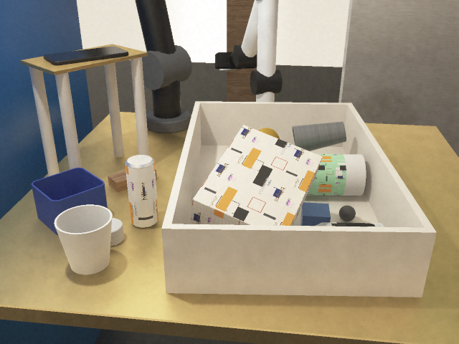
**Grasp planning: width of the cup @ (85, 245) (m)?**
Something like 0.077 m.

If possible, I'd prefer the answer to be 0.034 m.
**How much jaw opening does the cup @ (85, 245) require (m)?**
Looks like 0.077 m.

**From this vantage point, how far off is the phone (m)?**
Its depth is about 0.991 m.

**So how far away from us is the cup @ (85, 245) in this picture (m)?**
Around 0.768 m.

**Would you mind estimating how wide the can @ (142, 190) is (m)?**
Around 0.05 m, I'd say.

